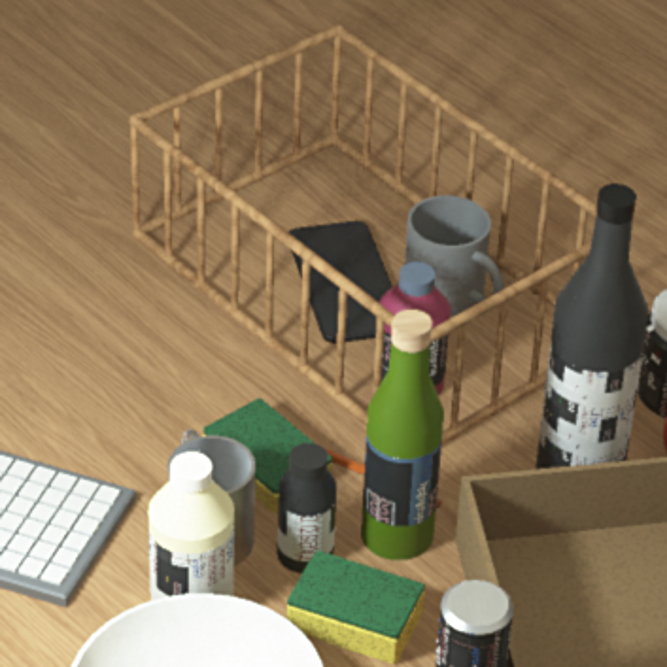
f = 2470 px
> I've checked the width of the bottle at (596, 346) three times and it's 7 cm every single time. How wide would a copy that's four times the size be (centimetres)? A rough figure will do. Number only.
28
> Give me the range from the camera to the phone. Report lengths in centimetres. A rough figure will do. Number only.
215
